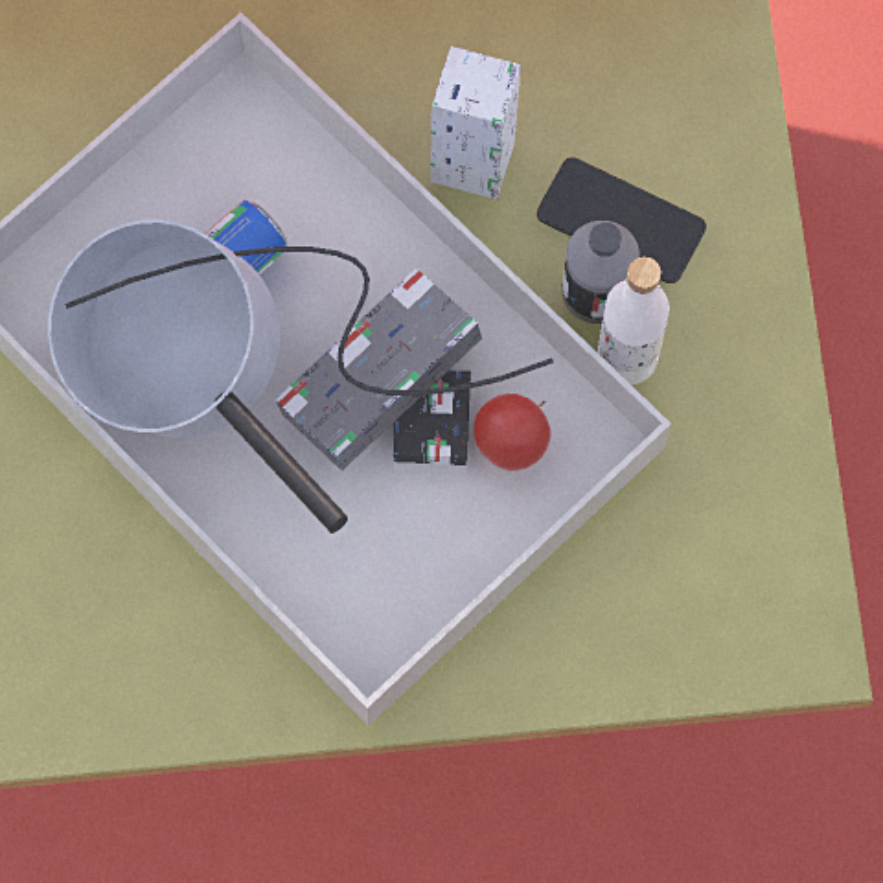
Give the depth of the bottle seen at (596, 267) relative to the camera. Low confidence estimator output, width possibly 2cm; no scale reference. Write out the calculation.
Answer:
Real size ≈ 5.6 cm
Edges: (566, 255), (619, 281)
Size in the image = √((619 - 566)² + (281 - 255)²) = 59 px
Focal length ≈ 3200 px
Depth = focal length × real size / size in the image = 3200 × 5.6 / 59 = 303.7 cm
